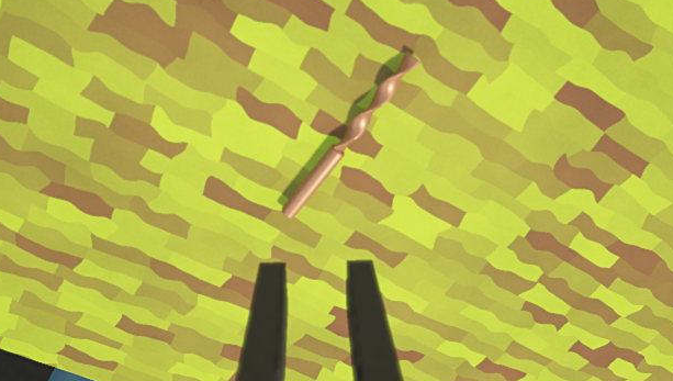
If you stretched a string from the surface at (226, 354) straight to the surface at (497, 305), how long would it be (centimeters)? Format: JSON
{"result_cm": 14.3}
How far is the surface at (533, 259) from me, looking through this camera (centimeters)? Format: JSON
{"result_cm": 25.8}
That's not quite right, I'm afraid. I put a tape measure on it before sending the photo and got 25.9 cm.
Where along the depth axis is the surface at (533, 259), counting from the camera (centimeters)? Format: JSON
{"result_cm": 25.9}
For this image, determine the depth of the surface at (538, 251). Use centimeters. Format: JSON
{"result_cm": 25.7}
